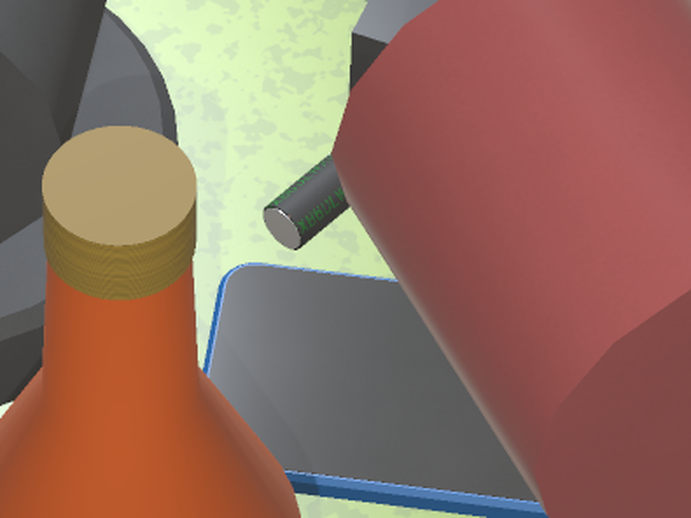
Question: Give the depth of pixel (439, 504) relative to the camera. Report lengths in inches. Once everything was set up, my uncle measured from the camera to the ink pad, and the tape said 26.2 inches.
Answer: 52.9 inches

